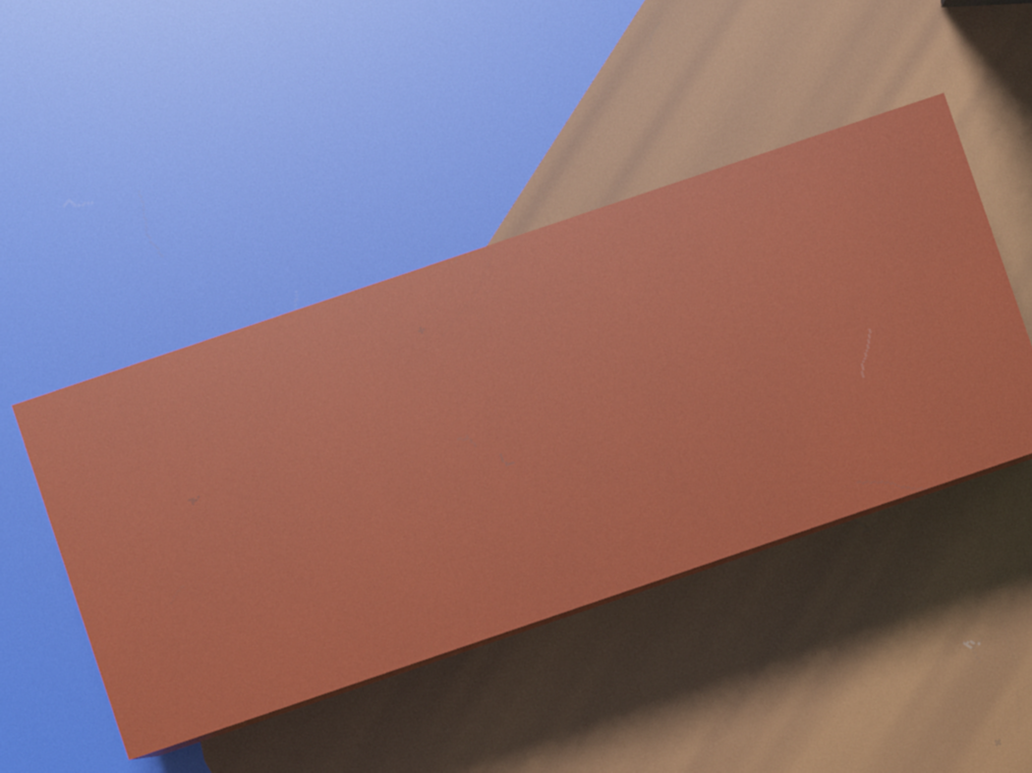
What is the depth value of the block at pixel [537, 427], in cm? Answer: roughly 52.1cm
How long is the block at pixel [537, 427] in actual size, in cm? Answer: roughly 12.1cm
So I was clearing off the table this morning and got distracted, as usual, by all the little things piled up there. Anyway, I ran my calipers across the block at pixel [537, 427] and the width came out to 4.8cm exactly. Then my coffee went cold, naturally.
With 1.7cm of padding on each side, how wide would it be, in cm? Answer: 8.2cm
